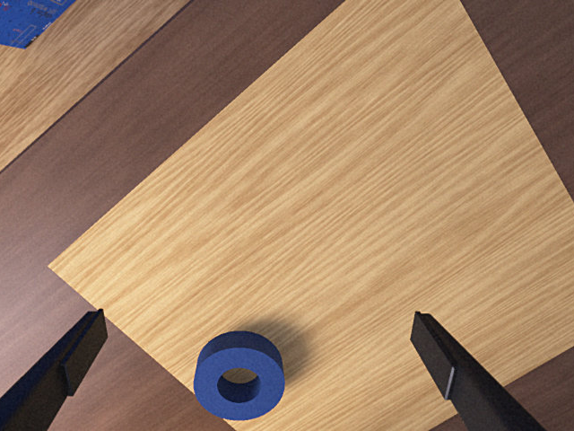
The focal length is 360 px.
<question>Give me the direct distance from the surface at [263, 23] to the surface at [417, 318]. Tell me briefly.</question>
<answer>17.2 centimeters</answer>
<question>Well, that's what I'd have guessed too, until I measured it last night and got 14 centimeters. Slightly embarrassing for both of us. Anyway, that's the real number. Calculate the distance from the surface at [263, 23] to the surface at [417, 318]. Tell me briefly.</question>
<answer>14 centimeters</answer>
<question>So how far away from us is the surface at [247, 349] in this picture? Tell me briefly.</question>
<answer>The depth is 20.3 centimeters.</answer>
